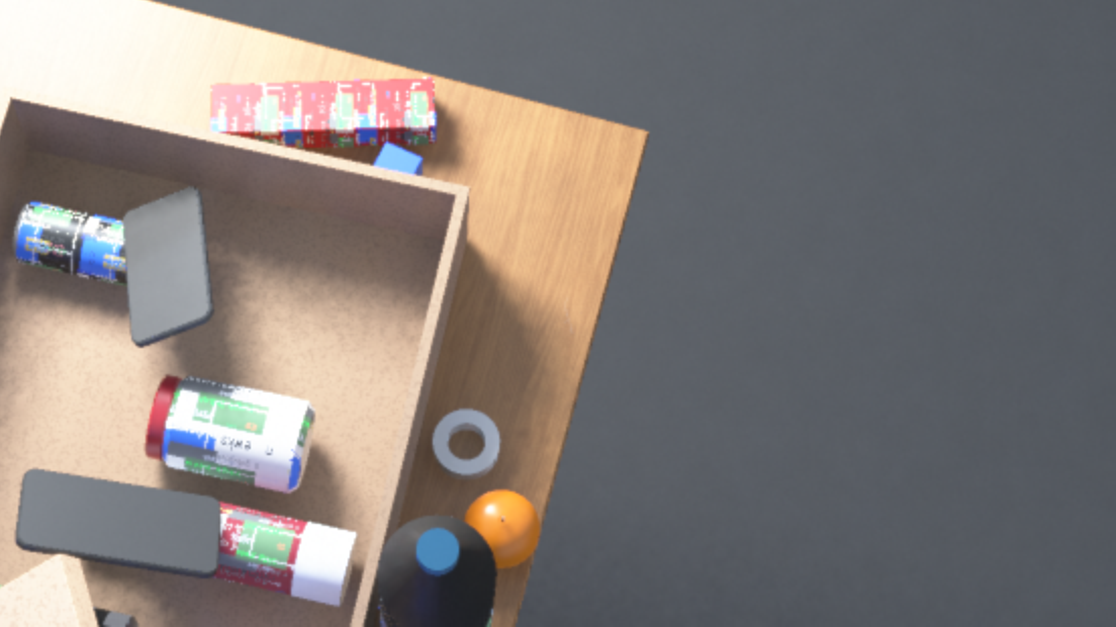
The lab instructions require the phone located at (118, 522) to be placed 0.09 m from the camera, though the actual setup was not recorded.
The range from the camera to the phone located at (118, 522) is 2.03 m.
